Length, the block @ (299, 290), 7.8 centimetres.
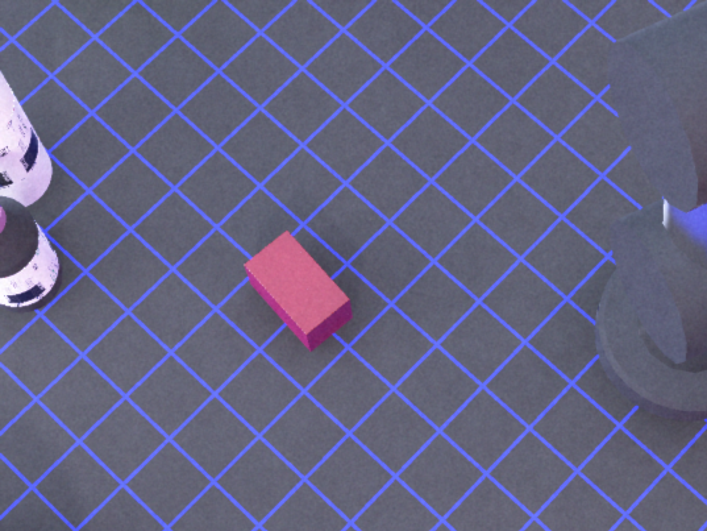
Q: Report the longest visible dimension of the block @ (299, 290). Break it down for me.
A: Actual span = 7.8 cm, as given
No estimate is needed, so the answer is 7.8 cm.
